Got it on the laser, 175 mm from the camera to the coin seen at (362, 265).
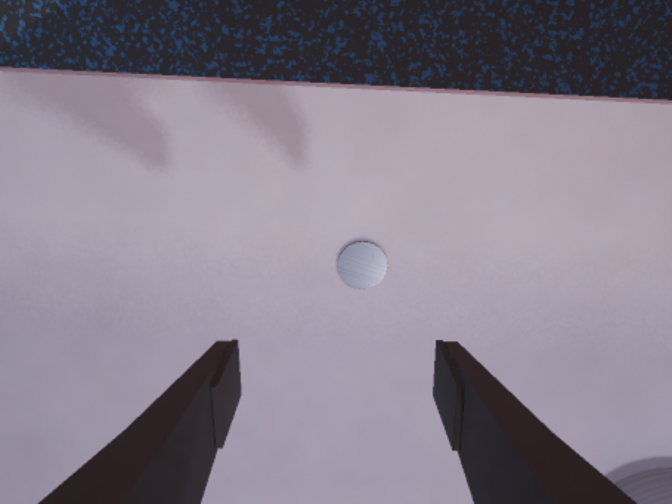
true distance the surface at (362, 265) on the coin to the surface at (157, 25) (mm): 582
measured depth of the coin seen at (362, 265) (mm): 175
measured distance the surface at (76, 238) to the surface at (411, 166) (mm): 133
